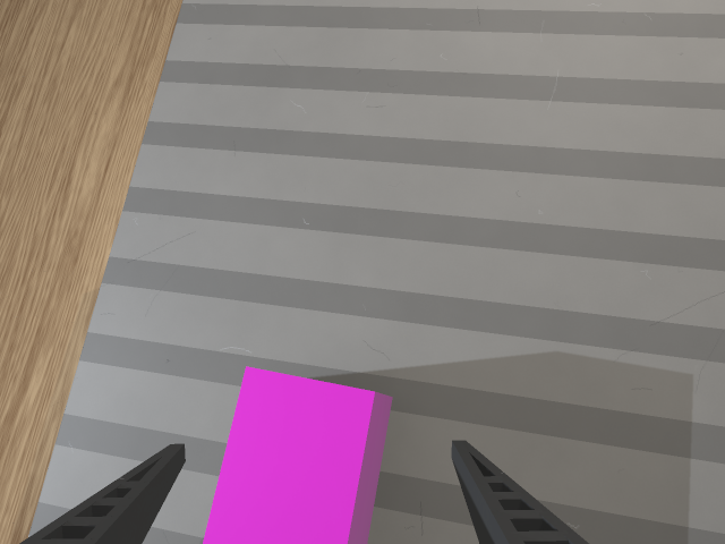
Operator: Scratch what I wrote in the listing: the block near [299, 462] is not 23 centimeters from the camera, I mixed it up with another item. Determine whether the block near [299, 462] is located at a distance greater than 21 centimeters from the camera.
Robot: nope
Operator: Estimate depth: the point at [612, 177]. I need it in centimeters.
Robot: ~28 centimeters
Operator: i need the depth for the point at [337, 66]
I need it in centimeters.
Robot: ~32 centimeters
